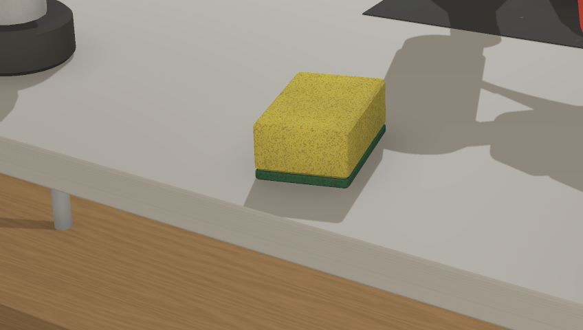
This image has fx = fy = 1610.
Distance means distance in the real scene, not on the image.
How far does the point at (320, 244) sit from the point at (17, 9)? 36.5 centimetres
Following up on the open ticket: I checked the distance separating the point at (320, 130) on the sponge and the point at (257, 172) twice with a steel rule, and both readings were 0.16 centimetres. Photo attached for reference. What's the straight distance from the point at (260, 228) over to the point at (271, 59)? 26.3 centimetres
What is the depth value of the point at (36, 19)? 120.4 centimetres
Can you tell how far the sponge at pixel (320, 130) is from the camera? 98.7 centimetres
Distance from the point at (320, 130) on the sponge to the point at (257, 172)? 0.16 centimetres can't be right. It looks like about 5.3 centimetres.
